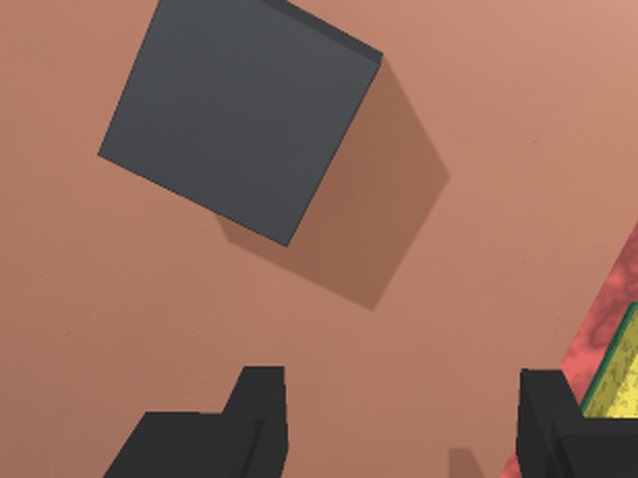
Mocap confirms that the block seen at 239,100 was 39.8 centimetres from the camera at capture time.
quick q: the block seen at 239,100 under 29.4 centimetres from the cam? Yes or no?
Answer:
No.
